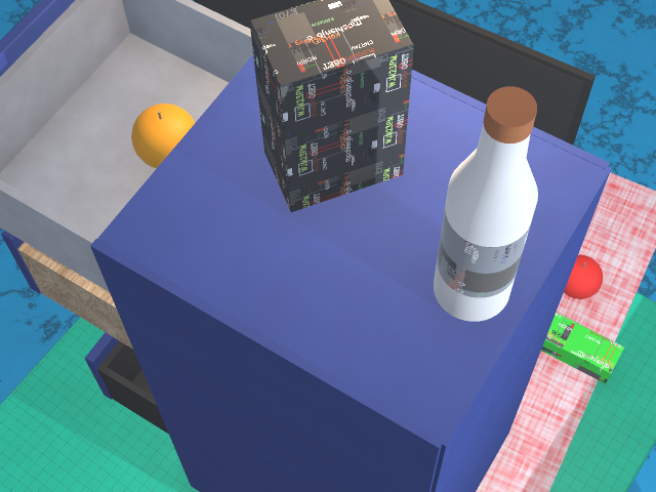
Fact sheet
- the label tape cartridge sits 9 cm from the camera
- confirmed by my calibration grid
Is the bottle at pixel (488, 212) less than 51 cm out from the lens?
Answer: No
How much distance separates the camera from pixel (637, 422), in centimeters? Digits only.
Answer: 145
